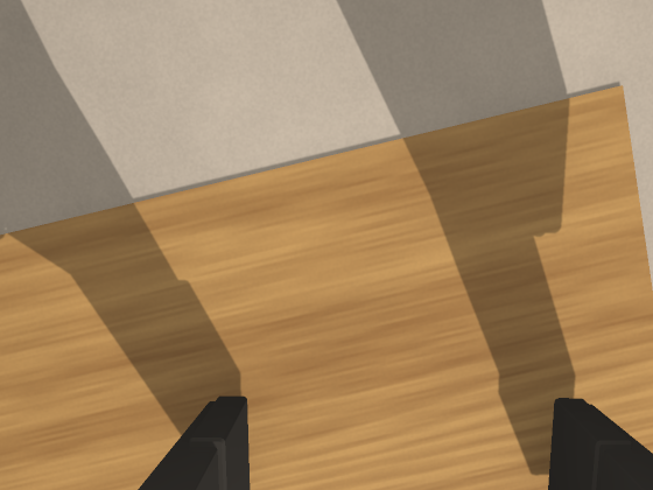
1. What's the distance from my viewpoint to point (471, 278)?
100 mm
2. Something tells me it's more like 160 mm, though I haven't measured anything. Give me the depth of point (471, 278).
100 mm
